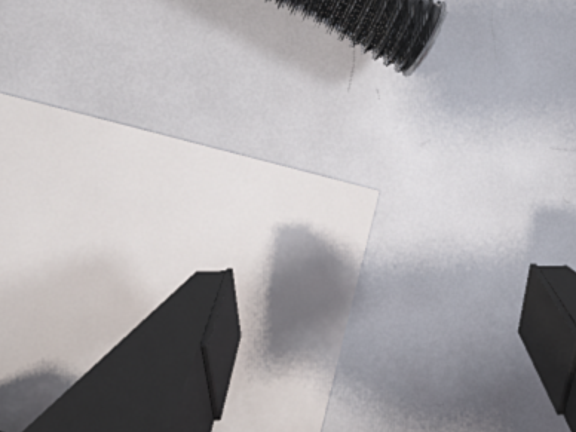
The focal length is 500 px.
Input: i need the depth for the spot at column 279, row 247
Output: 13.6 centimeters
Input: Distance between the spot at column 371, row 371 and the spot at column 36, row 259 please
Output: 9.2 centimeters
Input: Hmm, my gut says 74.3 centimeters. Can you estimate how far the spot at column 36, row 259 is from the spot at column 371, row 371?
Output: 9.2 centimeters
